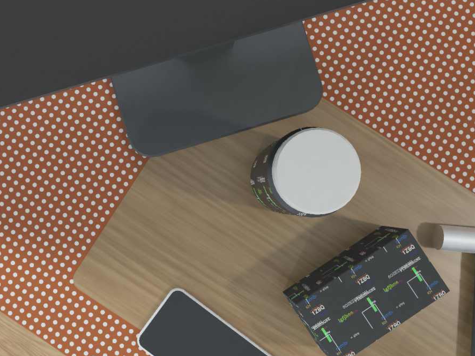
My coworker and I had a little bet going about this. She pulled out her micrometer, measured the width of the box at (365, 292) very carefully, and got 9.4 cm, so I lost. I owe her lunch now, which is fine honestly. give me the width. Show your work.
True span = 9.4 cm (from the question)
So the width is 9.4 cm.
